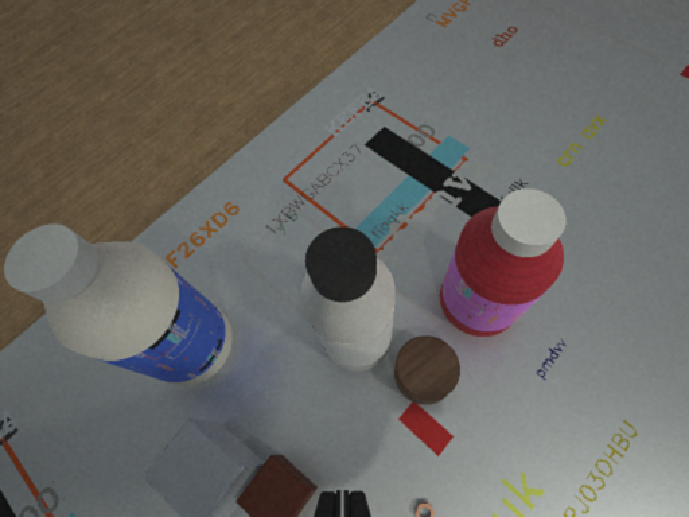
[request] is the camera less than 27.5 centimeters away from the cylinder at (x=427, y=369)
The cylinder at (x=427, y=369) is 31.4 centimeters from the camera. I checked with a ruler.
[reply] no
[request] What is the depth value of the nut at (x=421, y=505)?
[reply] approx. 30.2 centimeters
